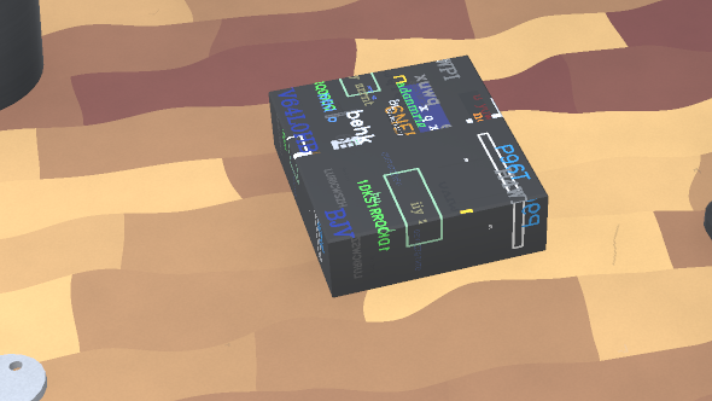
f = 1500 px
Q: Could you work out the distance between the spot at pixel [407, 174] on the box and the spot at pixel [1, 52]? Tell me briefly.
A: Close to 0.163 m.
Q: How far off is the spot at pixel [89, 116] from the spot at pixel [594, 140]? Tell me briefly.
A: About 0.187 m apart.
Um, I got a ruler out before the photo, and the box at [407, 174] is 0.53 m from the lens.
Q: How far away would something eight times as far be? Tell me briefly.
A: That would be 4.24 m.
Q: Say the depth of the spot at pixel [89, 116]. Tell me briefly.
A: That's 0.61 m.
